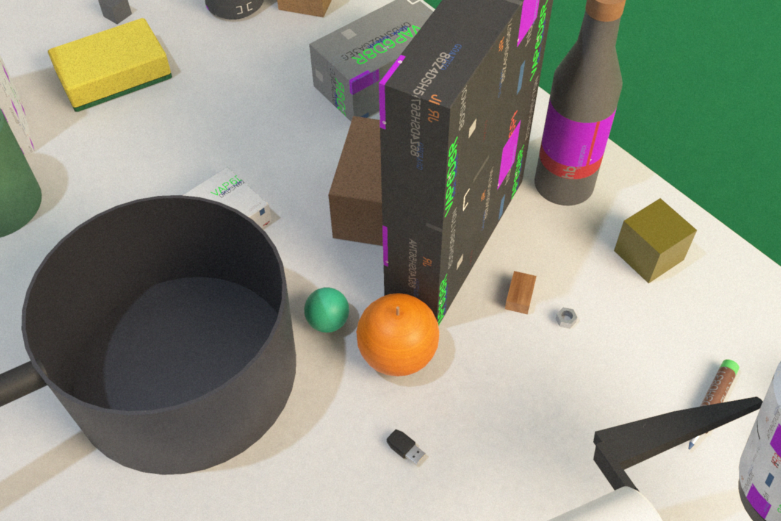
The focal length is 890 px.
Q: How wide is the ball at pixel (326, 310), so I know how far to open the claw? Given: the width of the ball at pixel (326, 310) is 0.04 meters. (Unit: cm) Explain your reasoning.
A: Physical span = 4.0 cm (as stated)
There's nothing to calculate: the width is 4.0 cm.
